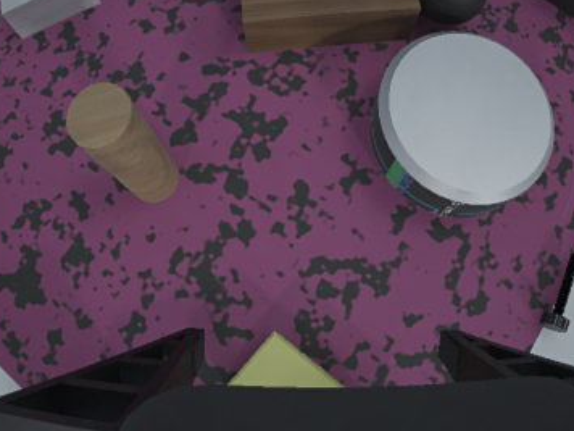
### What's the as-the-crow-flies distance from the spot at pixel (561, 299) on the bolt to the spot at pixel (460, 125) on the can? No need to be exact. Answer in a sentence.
The distance is about 10 centimetres.

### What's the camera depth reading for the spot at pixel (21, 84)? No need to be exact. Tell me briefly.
Around 25 centimetres.

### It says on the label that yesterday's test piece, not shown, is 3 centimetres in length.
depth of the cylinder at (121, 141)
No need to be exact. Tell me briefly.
About 16 centimetres.

